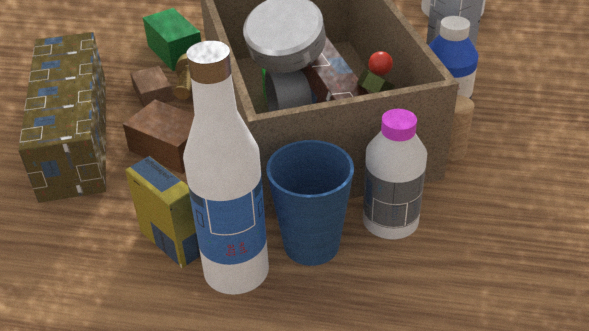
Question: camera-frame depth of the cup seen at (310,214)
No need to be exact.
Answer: around 23 inches

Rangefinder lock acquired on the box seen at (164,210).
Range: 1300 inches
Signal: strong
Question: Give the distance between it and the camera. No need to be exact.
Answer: That 1300 inches doesn't fit this picture. I'd estimate 23 inches.

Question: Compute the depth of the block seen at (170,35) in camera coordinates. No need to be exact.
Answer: around 34 inches

